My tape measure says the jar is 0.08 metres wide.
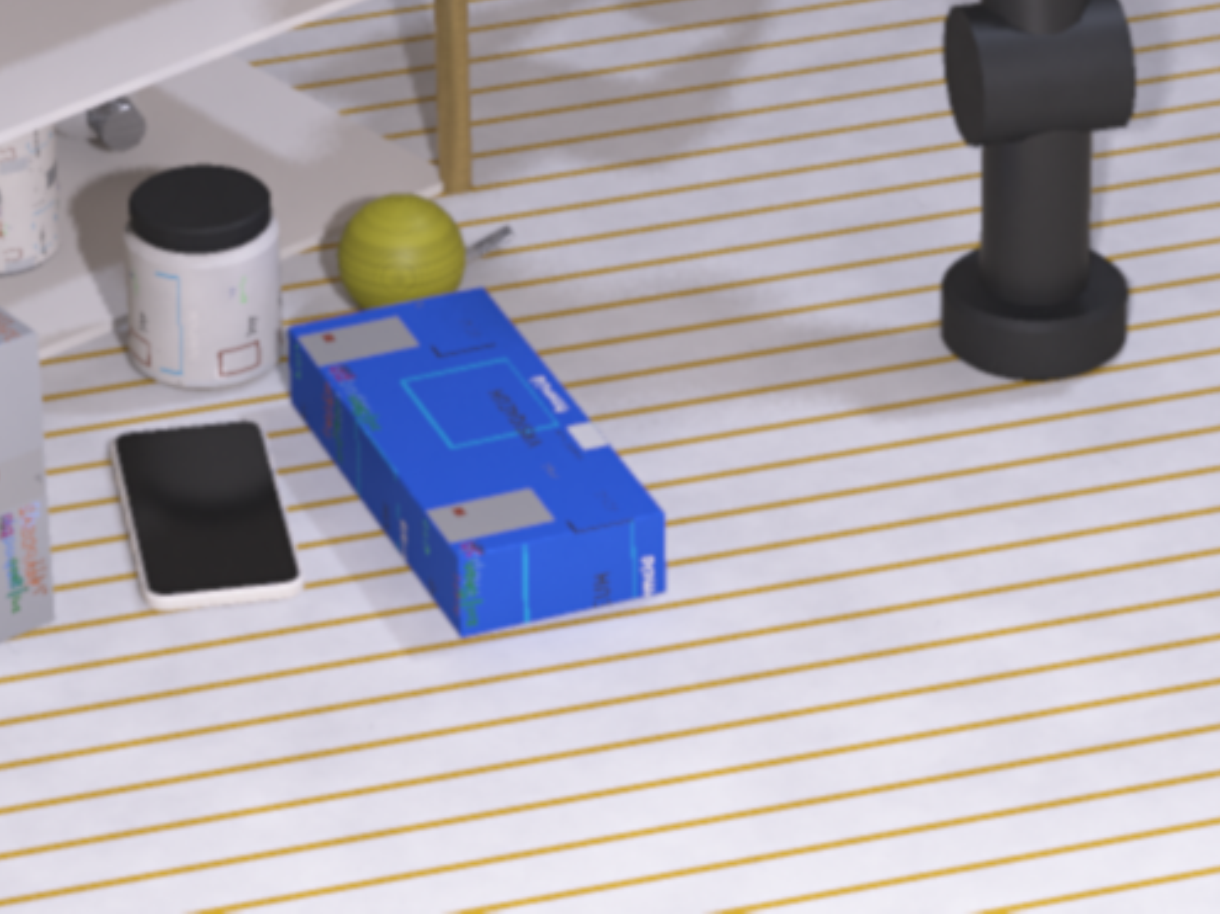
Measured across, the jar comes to 0.08 metres.
